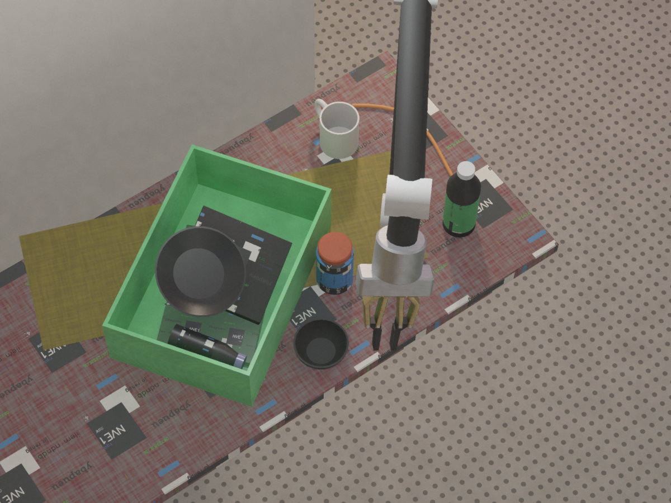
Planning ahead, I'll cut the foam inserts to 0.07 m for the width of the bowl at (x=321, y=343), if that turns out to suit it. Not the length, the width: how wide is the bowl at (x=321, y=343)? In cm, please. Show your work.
Distance from the camera ≈ 294.3 cm
Edge pixels: (302, 362), (339, 324)
Apparent span = √((339 − 302)² + (362 − 324)²) = 53 px
Focal length ≈ 1730 px
True span = distance from the camera × apparent span ÷ focal length = 294.3 × 53 ÷ 1730 = 9.0 cm
